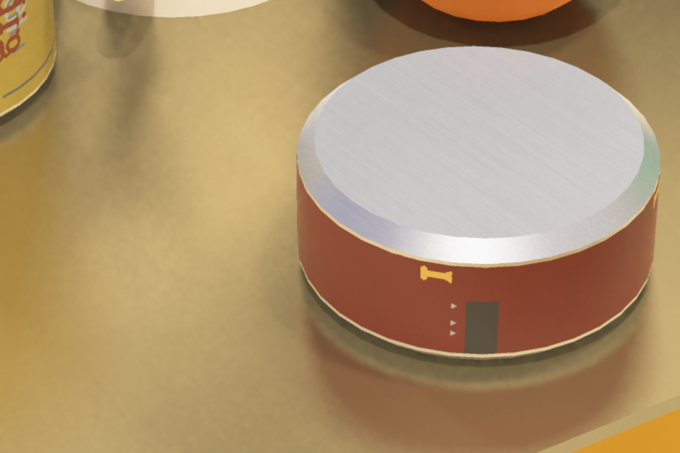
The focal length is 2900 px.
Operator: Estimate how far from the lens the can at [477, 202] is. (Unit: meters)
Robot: Approximately 0.656 metres.
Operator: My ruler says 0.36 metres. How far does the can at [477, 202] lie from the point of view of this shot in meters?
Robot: 0.36 metres.
